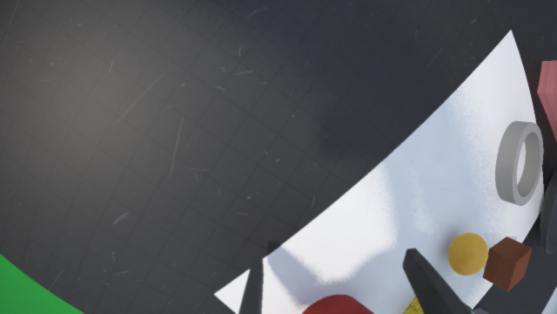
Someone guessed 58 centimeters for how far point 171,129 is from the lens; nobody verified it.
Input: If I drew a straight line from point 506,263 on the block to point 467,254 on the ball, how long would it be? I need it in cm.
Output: around 11 centimeters
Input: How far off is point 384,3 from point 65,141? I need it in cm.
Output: around 24 centimeters
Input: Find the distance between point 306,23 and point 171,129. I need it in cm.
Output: around 11 centimeters
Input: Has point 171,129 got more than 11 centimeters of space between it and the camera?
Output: yes
